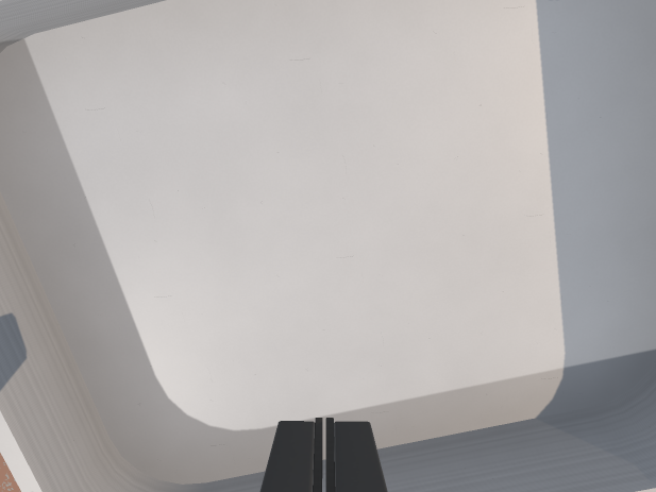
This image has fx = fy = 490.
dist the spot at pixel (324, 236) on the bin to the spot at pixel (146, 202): 7.4cm.
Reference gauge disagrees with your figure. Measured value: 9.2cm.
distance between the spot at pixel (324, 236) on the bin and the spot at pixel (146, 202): 9.2cm.
